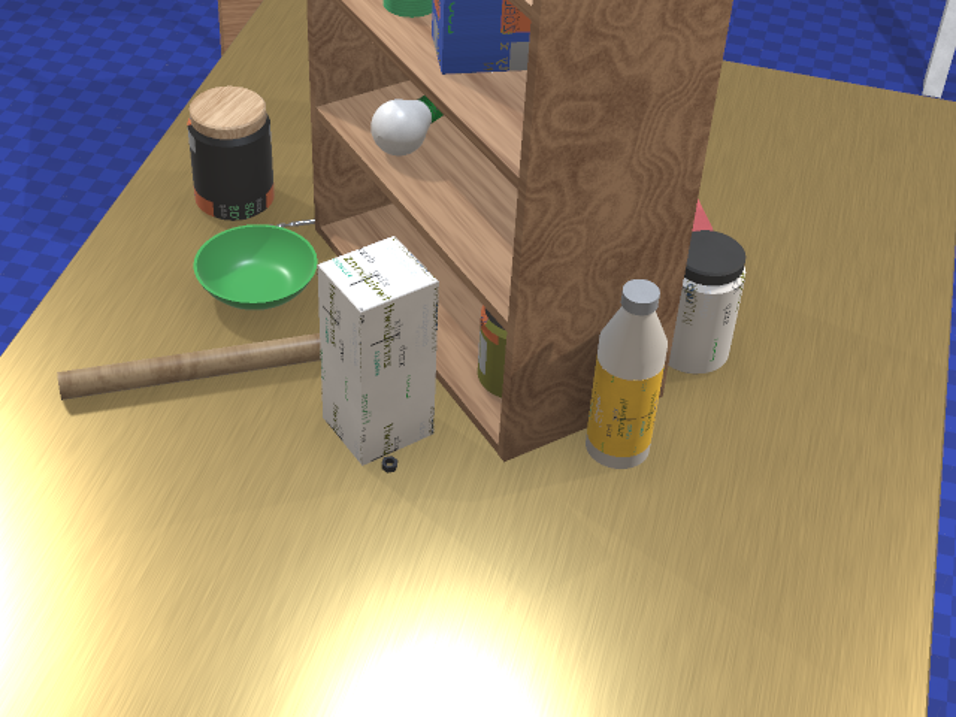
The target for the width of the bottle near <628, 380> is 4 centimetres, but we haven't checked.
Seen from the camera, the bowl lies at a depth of 150 centimetres.
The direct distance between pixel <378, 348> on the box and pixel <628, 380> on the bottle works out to 21 centimetres.
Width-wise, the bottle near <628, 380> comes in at 6 centimetres.
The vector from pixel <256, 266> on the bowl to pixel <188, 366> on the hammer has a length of 17 centimetres.
